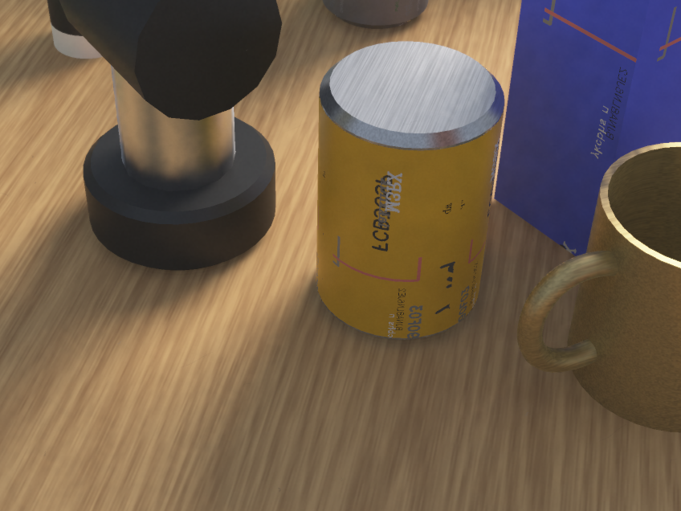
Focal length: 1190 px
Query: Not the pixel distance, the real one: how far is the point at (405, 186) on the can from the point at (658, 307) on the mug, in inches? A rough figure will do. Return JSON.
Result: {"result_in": 4}
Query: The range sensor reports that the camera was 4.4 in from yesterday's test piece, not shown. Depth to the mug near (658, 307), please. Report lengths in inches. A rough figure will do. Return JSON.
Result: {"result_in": 17}
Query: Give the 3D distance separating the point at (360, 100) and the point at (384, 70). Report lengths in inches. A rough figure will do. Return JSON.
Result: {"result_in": 1}
